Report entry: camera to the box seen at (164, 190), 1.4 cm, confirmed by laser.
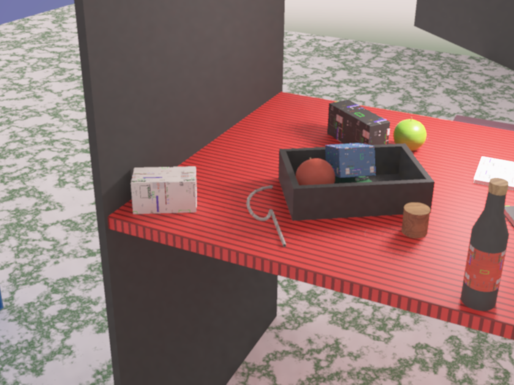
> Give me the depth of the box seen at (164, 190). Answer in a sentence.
About 1.43m, going by the photo. Is 1.4 cm a typo?
